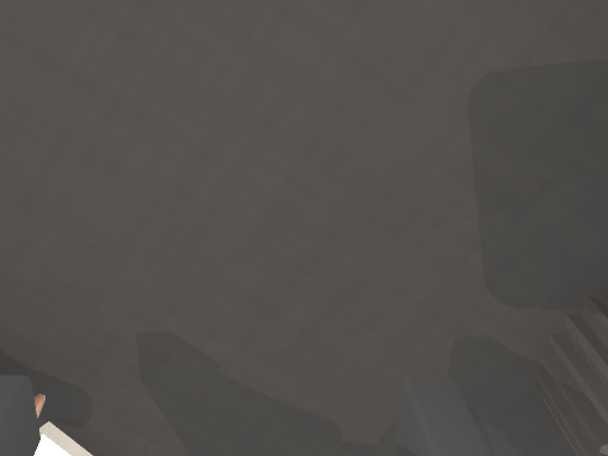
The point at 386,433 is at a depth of 0.133m.
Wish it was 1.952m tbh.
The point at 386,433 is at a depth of 0.133m.
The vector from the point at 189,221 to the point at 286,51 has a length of 0.035m.
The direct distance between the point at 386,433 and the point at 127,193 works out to 0.077m.
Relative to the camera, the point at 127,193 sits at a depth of 0.104m.
